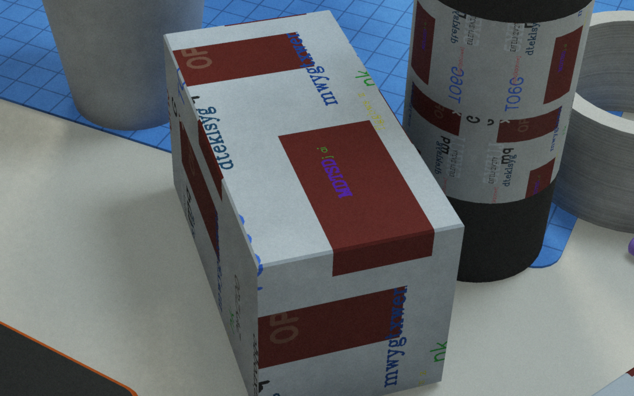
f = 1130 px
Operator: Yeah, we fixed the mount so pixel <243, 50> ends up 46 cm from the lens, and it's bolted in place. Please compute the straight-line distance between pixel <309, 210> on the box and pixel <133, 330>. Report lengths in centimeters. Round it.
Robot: 11 cm
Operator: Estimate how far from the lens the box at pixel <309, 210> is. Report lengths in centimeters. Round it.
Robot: 39 cm
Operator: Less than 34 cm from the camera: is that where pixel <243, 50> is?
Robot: no
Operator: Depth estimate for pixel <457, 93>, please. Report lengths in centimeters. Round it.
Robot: 42 cm
